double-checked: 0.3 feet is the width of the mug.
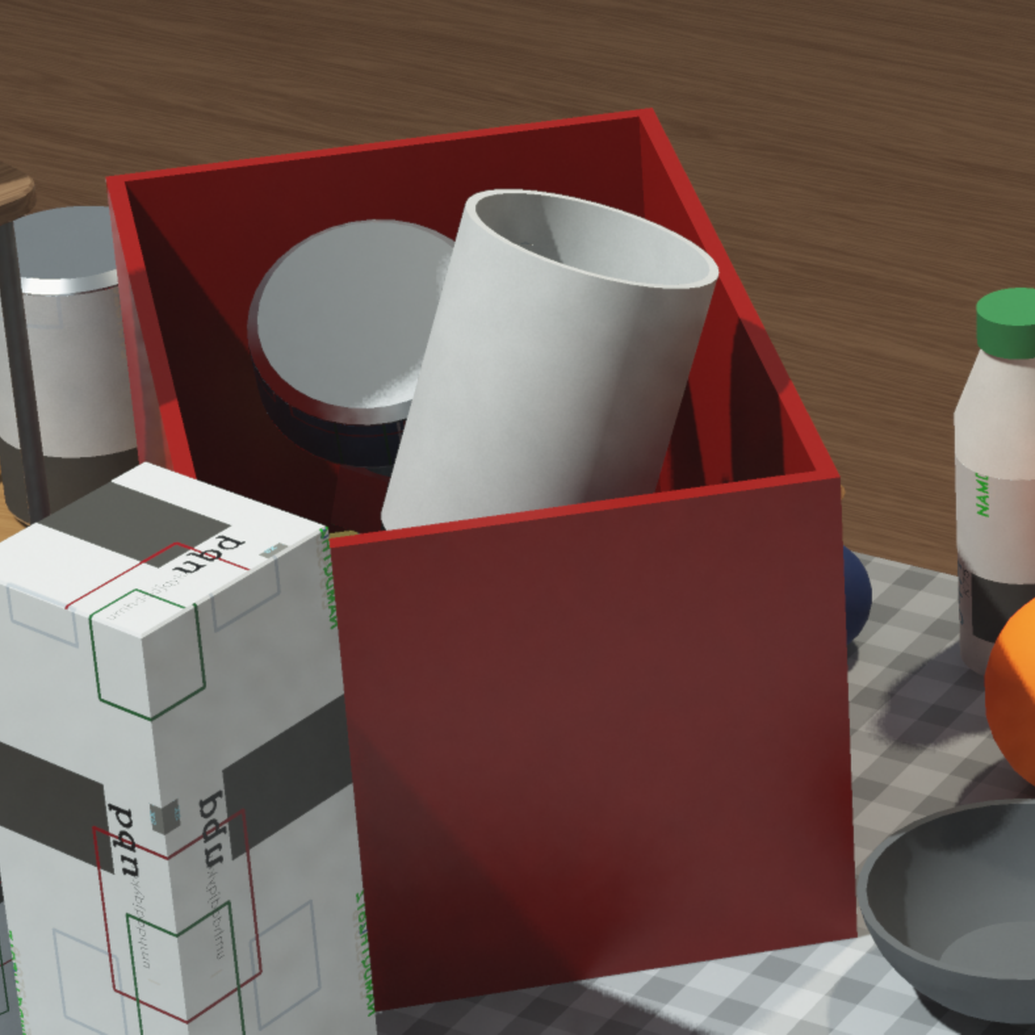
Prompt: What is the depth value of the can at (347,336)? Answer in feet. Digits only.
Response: 5.8

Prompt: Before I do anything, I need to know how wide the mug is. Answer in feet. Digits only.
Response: 0.3

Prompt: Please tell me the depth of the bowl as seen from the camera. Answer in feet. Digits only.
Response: 5.6

